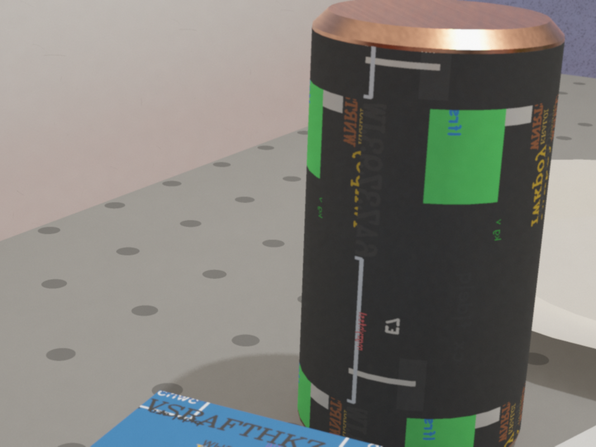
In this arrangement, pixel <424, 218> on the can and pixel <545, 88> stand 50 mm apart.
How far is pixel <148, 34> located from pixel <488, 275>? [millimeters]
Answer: 481
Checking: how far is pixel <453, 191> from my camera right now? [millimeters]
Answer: 298
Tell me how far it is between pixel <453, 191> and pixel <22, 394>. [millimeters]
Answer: 172
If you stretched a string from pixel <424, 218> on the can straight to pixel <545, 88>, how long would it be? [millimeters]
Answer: 50
